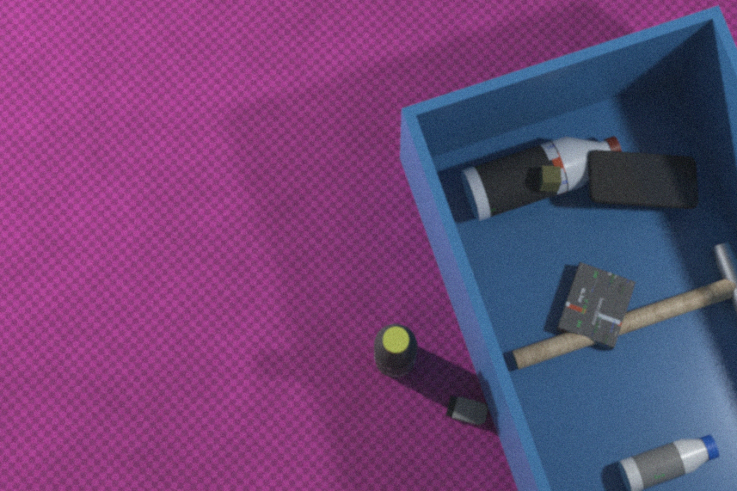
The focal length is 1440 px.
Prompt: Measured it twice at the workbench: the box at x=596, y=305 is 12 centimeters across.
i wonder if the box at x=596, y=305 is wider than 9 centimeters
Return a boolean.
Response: True

